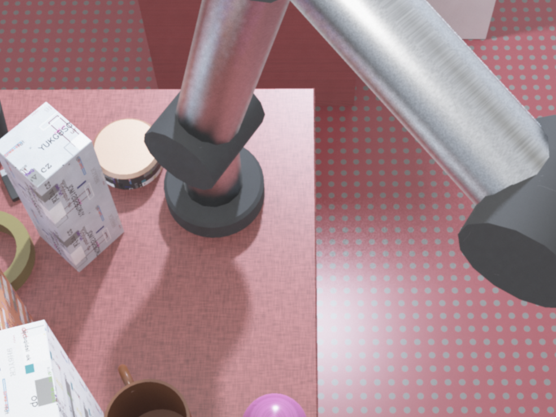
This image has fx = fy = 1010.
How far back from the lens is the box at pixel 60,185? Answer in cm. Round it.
102
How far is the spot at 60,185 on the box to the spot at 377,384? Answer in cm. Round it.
113
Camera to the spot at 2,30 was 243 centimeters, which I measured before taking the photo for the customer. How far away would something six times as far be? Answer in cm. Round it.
1458
